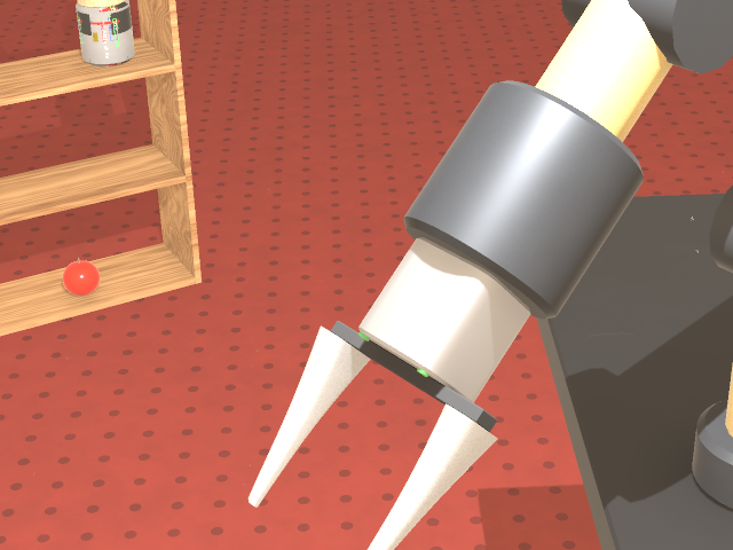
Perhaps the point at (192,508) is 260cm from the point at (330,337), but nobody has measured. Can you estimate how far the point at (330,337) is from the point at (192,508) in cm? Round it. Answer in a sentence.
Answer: A straight line from the point at (192,508) to the point at (330,337) would be 132cm long.
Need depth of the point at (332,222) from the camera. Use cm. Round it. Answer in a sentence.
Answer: The camera is separated from the point at (332,222) by 257cm.
